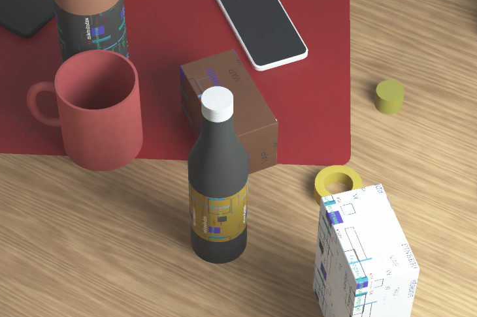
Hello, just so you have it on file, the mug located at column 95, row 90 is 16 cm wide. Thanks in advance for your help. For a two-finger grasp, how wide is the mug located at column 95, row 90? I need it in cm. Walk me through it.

Physical size ≈ 16.0 cm (given)
No estimate is needed, so the answer is 16.0 cm.
